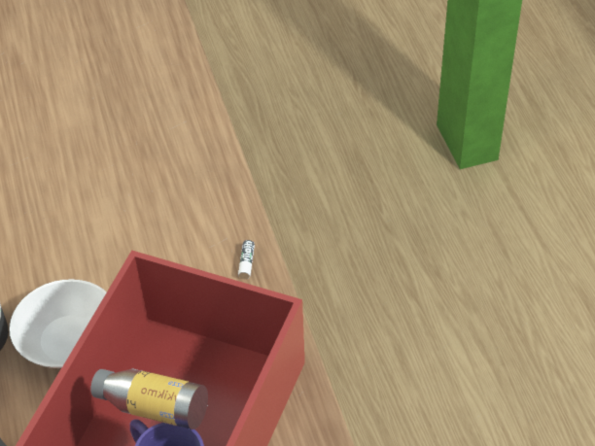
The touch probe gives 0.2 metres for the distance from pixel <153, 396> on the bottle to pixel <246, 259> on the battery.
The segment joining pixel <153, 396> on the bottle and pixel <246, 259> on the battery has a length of 0.2 metres.
